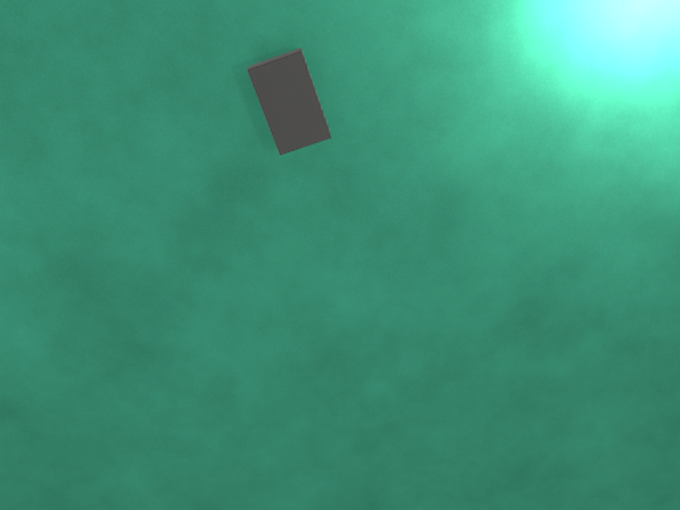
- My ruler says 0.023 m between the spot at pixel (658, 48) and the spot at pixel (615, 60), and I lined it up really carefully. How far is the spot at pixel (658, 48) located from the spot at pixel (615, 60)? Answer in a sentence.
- It comes to 0.023 m.
